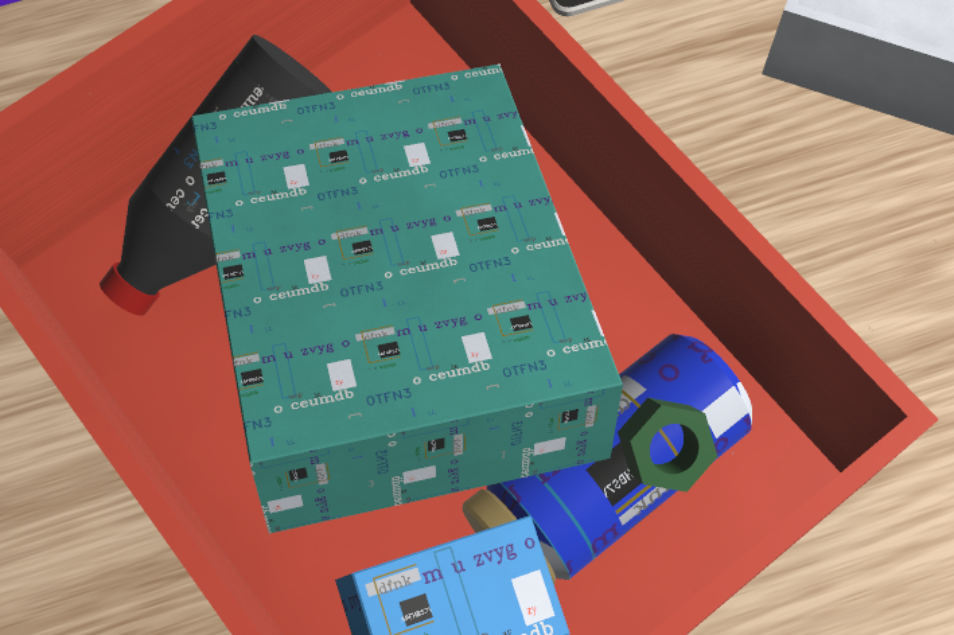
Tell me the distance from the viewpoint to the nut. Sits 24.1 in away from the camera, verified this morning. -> 24.1 in
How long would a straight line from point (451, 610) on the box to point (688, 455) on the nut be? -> ~5.5 in
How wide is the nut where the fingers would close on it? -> ~1.7 in
